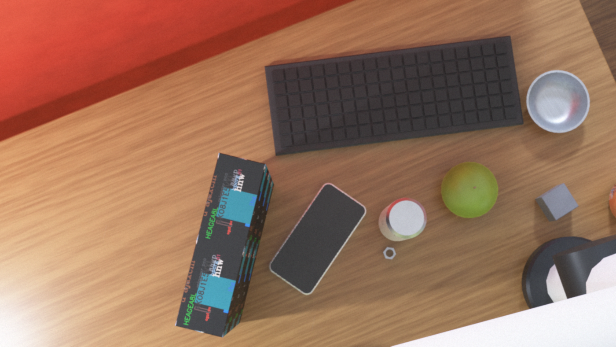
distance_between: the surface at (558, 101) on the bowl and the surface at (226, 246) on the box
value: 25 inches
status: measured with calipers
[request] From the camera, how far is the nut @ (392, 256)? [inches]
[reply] Around 58.8 inches.
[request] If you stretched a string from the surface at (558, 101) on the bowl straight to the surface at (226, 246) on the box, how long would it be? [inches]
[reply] 25 inches.
